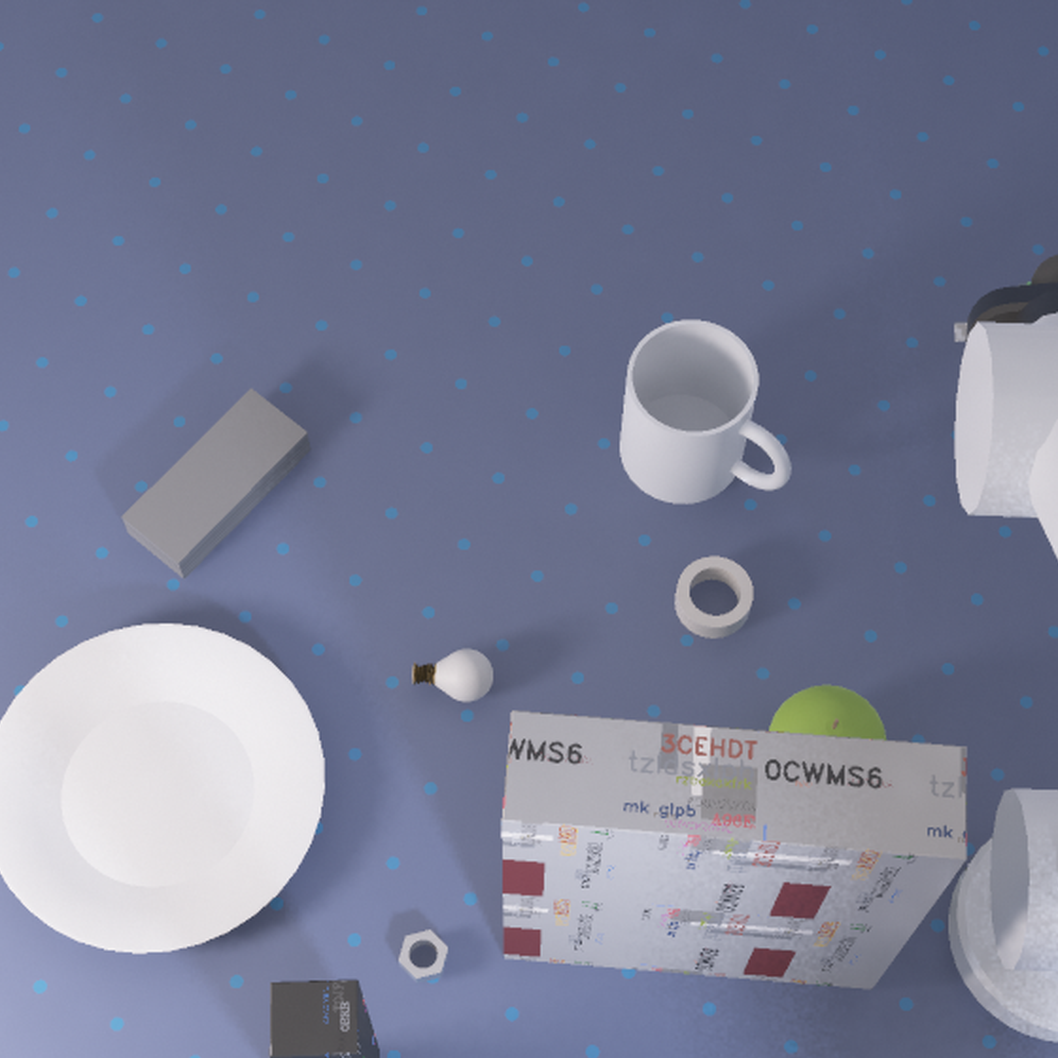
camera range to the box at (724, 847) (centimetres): 101
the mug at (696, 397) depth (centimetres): 140.3
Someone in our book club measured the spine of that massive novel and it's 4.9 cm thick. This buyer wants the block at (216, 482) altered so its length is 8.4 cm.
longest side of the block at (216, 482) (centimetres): 12.2
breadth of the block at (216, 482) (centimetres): 5.4
